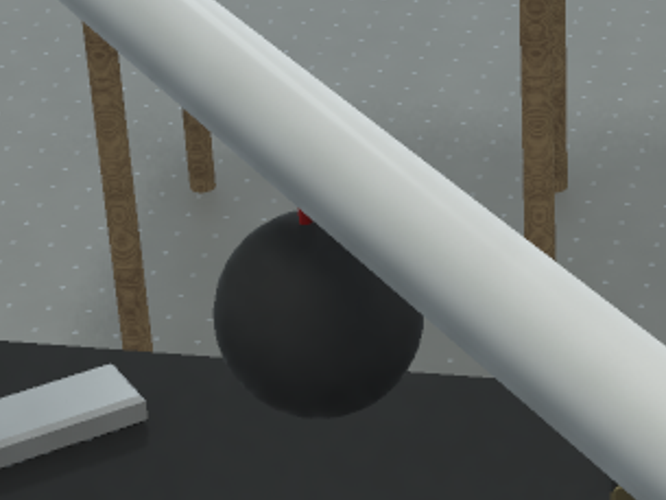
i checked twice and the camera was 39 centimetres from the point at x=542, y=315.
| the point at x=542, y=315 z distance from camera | 39 centimetres |
